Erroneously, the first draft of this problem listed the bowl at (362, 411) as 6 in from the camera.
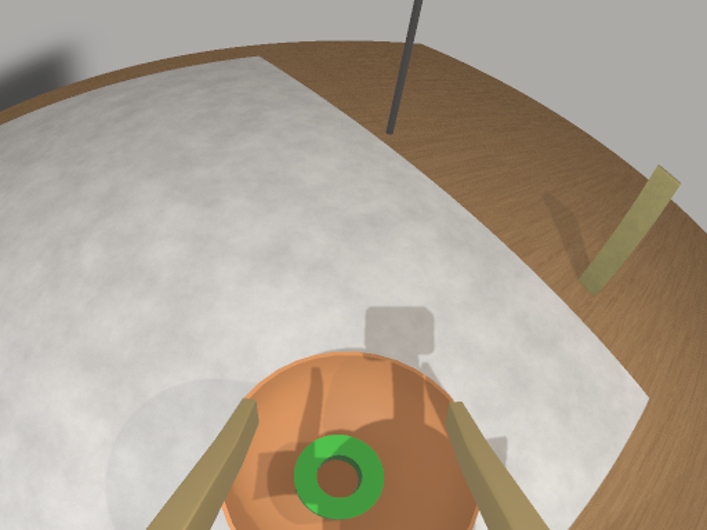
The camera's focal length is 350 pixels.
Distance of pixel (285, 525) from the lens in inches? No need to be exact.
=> 8 in
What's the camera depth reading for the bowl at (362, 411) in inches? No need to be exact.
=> 10 in
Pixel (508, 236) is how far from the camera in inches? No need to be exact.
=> 69 in
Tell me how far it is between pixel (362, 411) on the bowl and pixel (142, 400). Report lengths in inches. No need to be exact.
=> 7 in
